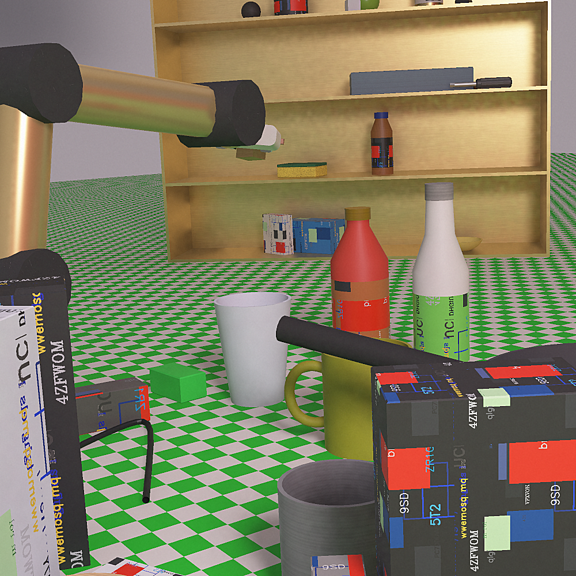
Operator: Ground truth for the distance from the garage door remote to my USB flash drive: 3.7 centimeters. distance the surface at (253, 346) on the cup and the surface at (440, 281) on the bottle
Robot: 20.8 centimeters
